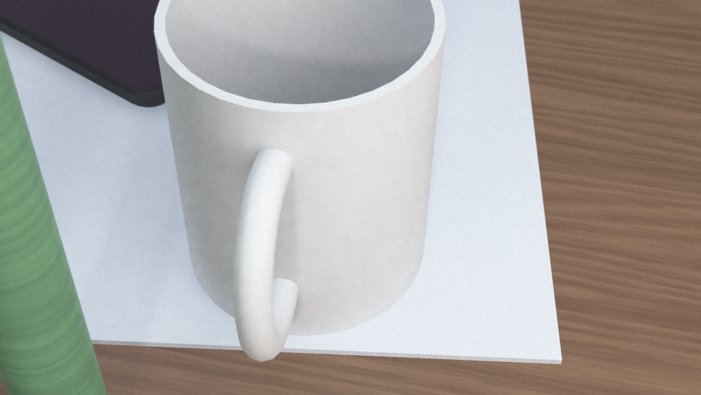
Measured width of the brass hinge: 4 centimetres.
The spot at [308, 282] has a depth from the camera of 30 centimetres.
